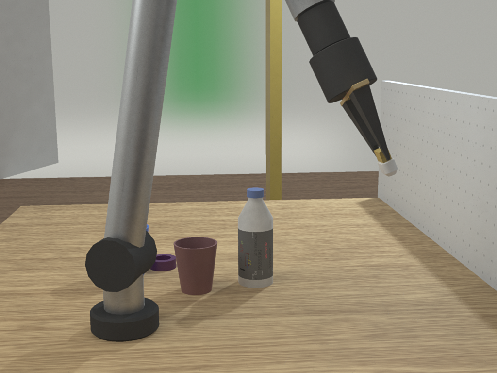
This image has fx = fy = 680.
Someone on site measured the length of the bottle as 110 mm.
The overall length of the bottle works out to 110 mm.
